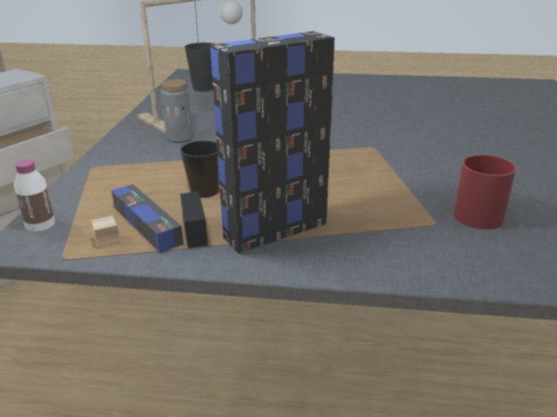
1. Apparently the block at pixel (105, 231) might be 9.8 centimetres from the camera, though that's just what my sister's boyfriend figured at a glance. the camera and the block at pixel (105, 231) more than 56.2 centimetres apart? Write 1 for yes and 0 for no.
1
